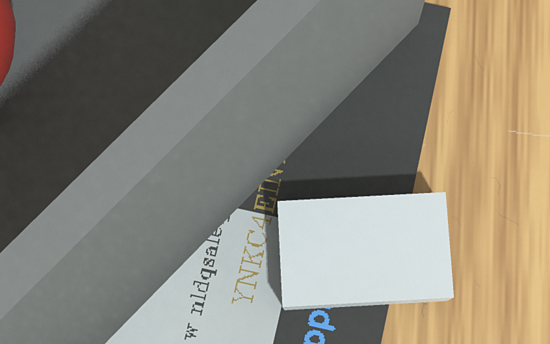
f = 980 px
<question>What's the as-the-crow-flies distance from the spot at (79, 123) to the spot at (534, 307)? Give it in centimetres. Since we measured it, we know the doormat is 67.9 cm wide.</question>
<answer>17 cm.</answer>
